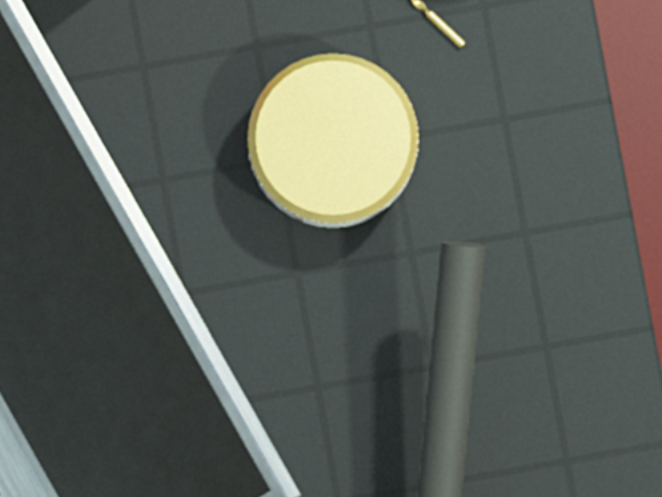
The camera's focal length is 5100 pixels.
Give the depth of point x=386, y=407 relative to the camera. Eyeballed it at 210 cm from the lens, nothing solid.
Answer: Approximately 257 cm
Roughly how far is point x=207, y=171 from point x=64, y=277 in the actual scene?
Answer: Approximately 15 cm
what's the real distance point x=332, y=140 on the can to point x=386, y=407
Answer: Approximately 14 cm
